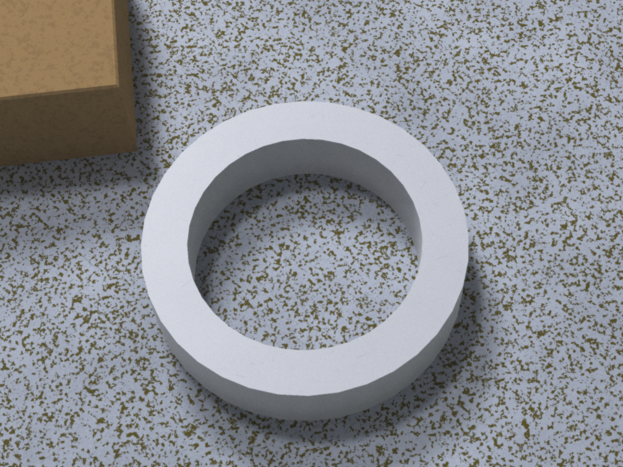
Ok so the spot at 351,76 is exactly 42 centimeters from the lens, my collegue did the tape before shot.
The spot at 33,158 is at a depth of 40.6 centimeters.
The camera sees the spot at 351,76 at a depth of 42 centimeters.
